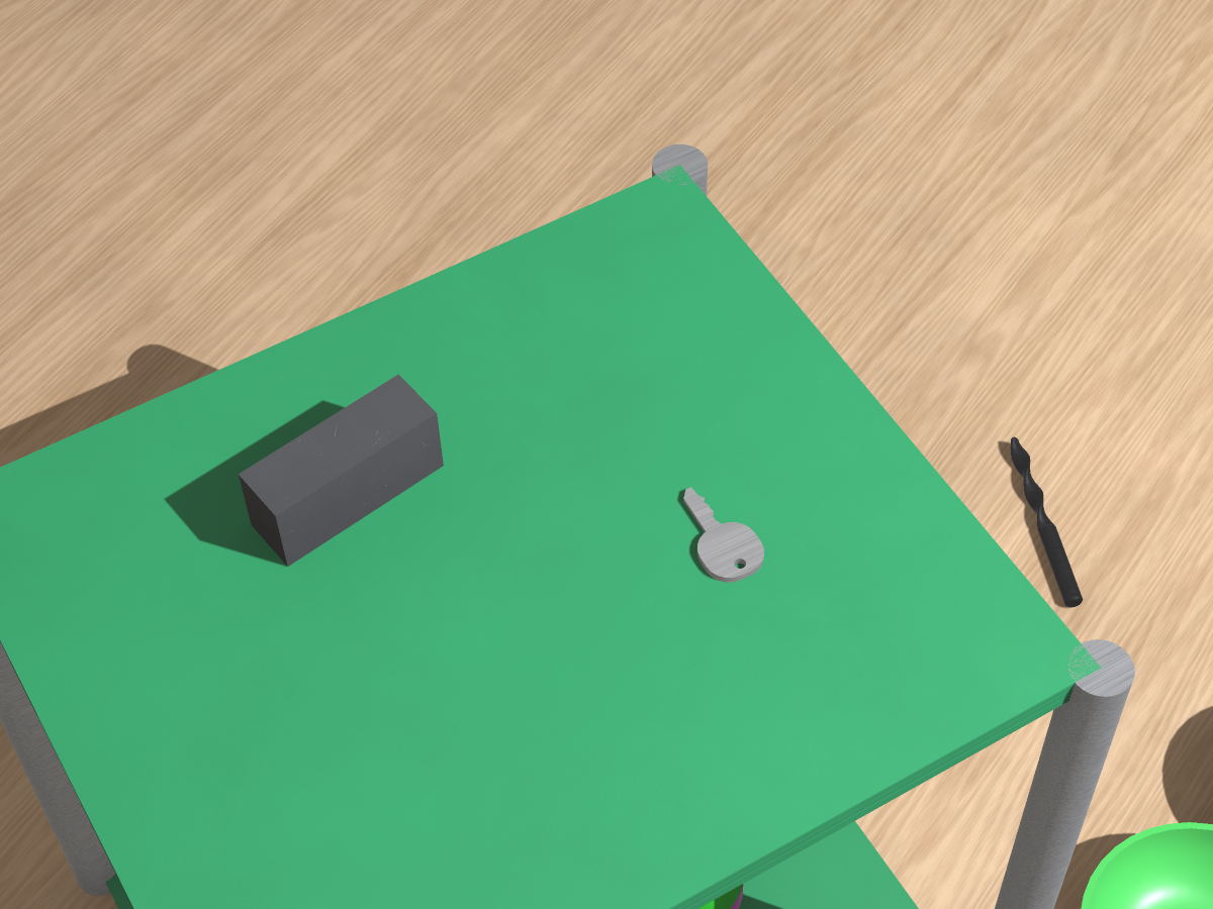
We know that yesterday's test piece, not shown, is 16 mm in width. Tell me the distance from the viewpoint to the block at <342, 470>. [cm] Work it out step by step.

Real size ~ 3.6 cm
Opposite edges: (316, 427), (371, 511)
Size in the image = sqrt((371 - 316)**2 + (511 - 427)**2) = 100 px
Focal length ~ 2220 px
Distance = focal length * real size / size in the image = 2220 * 3.6 / 100 = 79.9 cm
